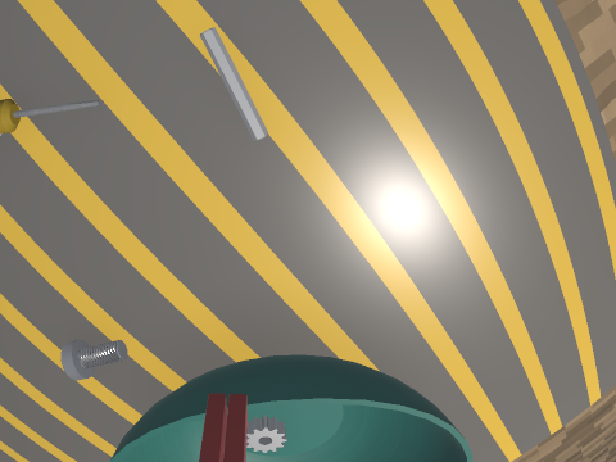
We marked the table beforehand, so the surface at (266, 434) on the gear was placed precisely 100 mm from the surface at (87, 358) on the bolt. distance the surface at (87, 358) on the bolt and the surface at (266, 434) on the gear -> 100 mm
